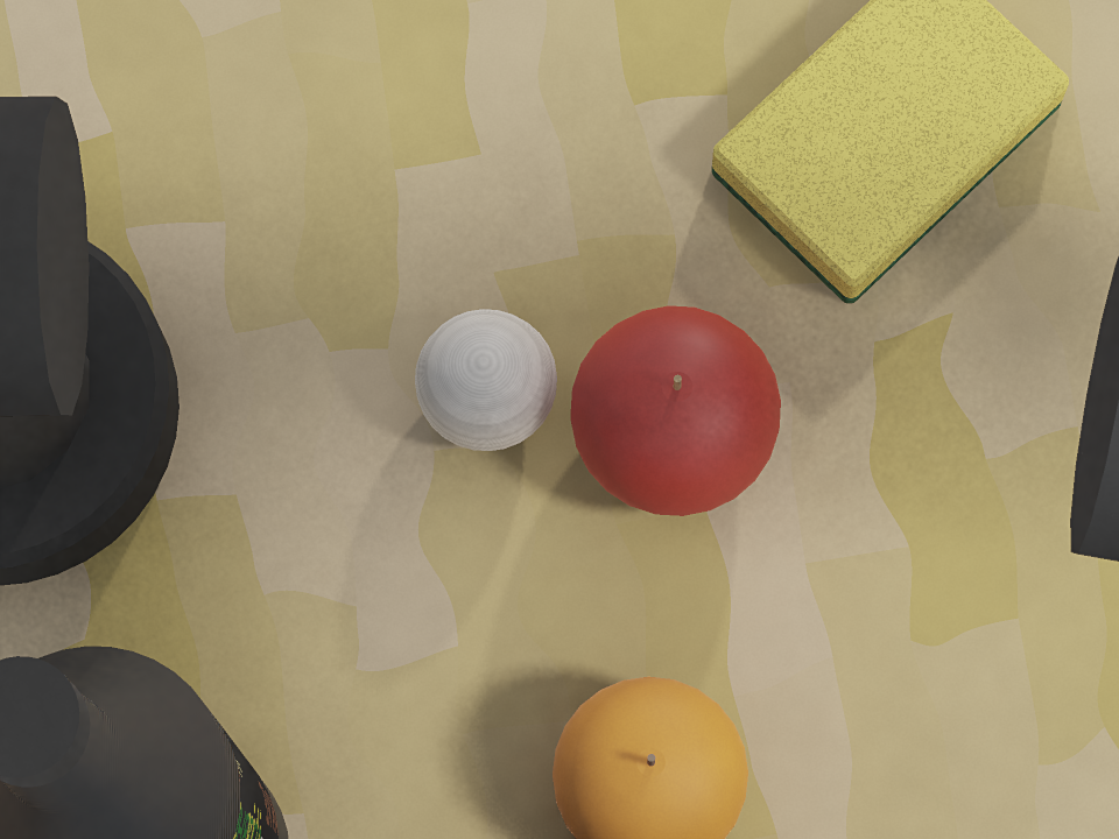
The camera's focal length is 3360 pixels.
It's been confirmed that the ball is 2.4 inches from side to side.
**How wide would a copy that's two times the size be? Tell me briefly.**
That comes to 4.8 inches.

